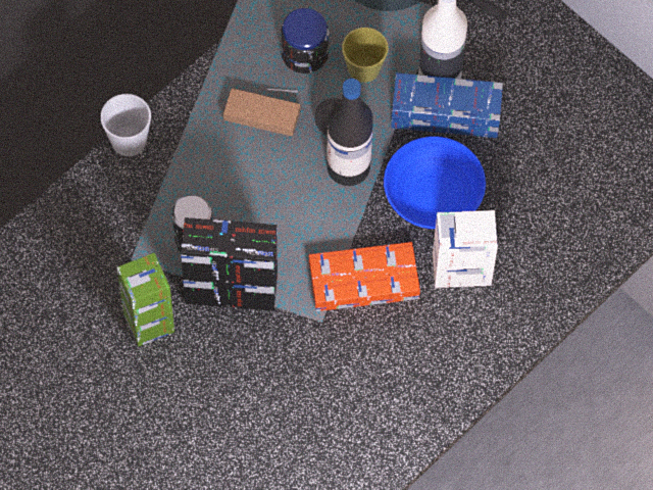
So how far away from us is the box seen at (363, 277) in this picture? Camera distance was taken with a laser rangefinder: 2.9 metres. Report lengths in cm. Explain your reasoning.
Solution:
Depth = 290.0 cm (given)
There's nothing to calculate: the depth is 290.0 cm.
